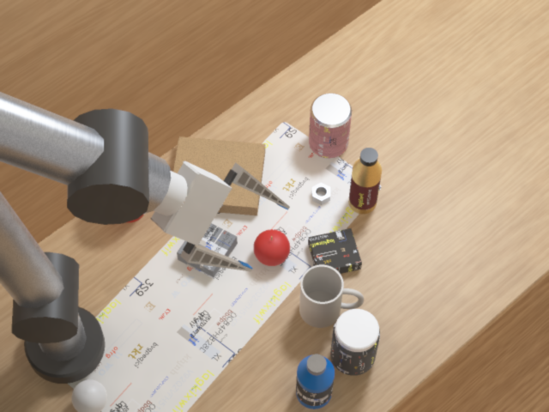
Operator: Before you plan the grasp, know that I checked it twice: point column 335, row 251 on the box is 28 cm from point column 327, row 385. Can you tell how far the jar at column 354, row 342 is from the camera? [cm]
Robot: 175 cm
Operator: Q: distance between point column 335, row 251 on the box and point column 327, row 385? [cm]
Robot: 28 cm
